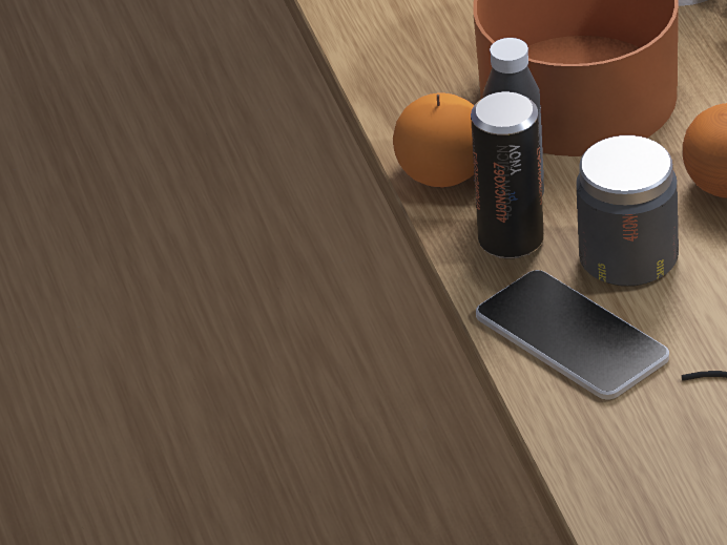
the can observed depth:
339cm
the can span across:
5cm
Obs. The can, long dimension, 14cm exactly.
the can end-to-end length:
14cm
